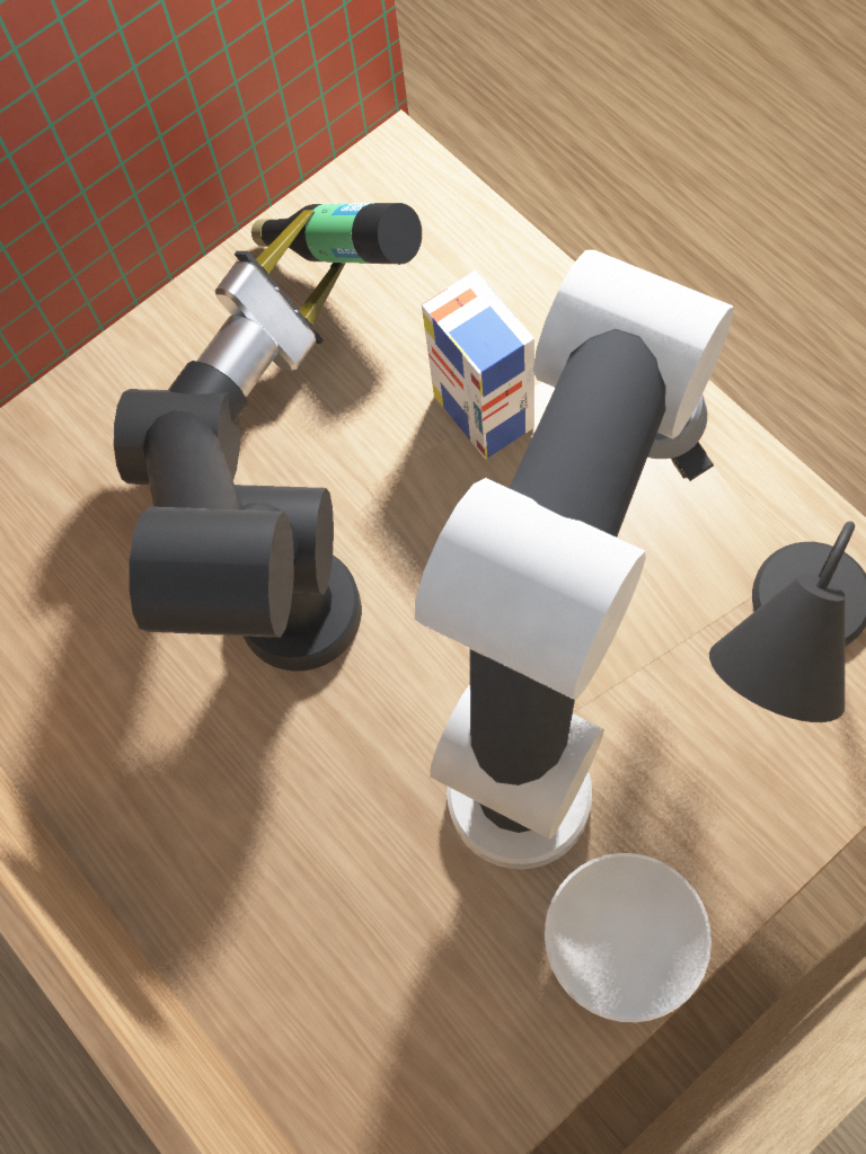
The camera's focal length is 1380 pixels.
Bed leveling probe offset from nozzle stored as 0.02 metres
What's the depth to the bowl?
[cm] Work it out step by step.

Physical size ≈ 14.4 cm
Edges: (545, 937), (710, 937)
Apparent size = 710 − 545 = 165 px
Depth = focal length × physical size / apparent size = 1380 × 14.4 / 165 = 120.4 cm
